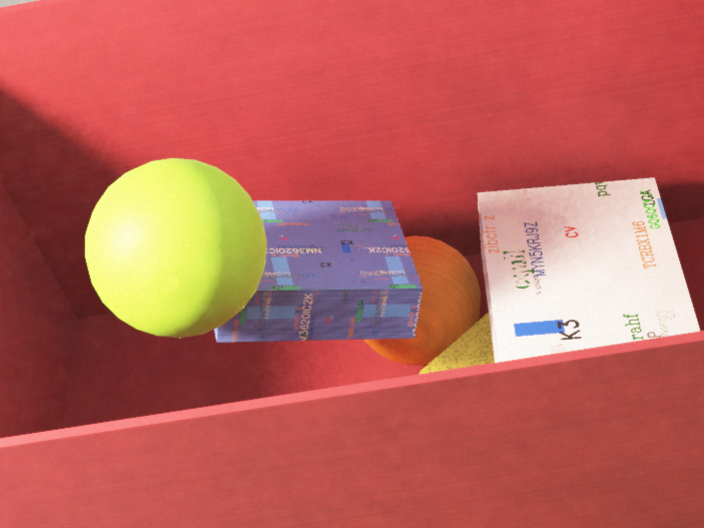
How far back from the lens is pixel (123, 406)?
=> 94.9cm.
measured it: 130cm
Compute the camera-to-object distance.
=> 130cm.
